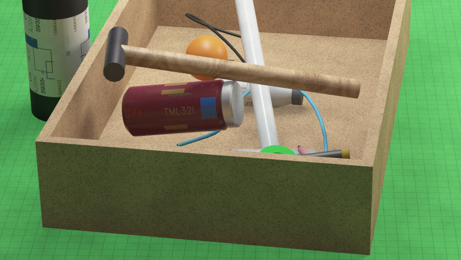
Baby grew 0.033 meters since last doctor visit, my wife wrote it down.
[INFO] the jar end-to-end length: 0.16 meters
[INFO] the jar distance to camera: 1.98 meters
